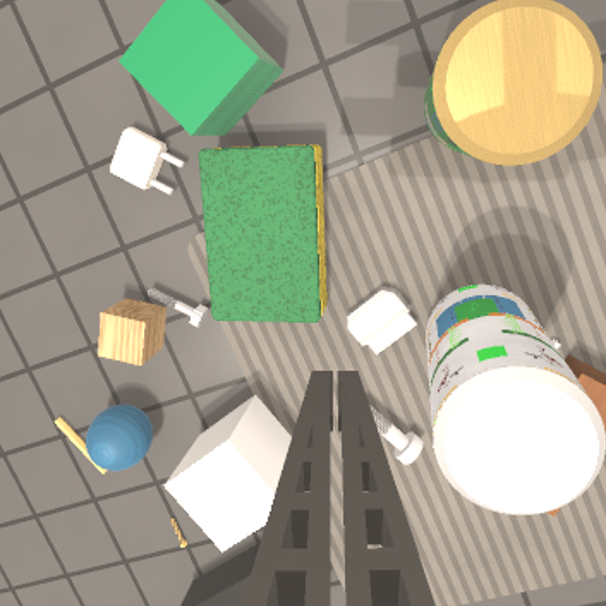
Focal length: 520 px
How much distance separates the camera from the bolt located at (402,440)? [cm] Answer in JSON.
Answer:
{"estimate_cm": 34}
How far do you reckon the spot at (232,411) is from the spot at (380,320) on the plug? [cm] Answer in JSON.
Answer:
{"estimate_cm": 12.6}
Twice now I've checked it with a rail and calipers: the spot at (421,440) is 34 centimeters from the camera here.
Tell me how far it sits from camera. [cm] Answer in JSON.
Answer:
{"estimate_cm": 34}
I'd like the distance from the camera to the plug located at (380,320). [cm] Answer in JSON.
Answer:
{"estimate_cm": 31.8}
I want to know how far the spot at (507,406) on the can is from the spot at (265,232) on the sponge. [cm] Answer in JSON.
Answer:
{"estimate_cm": 15.8}
